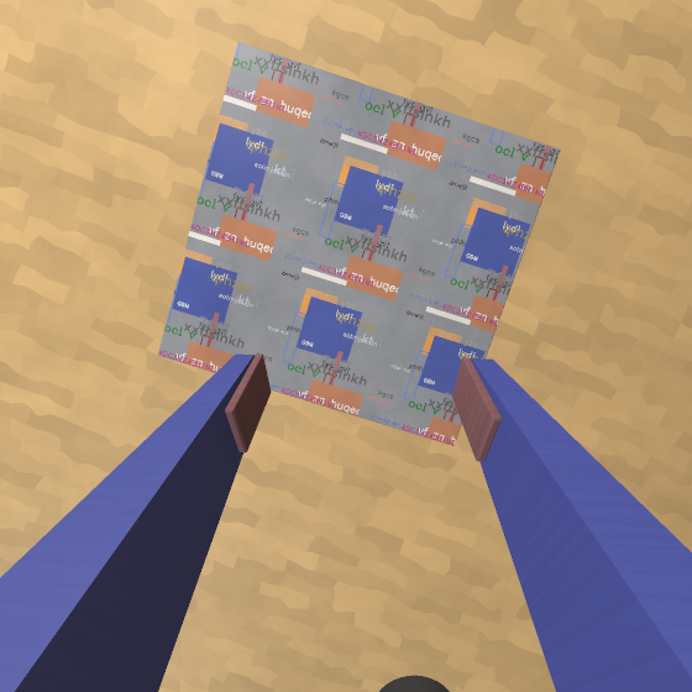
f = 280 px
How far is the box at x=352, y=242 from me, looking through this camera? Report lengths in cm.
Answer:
Close to 21.9 cm.
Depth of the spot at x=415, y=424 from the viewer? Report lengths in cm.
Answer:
23.2 cm from the camera.
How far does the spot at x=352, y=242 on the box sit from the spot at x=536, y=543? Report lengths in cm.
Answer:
My estimate is 20.5 cm.
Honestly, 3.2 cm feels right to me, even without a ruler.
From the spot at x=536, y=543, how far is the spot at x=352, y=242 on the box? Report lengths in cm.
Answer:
About 20.5 cm apart.
